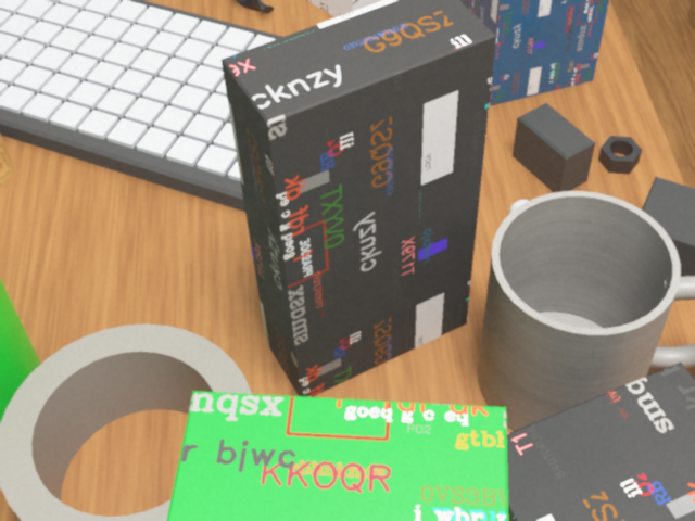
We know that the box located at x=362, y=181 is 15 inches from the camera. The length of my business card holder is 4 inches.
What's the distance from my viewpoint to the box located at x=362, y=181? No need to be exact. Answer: 15 inches.
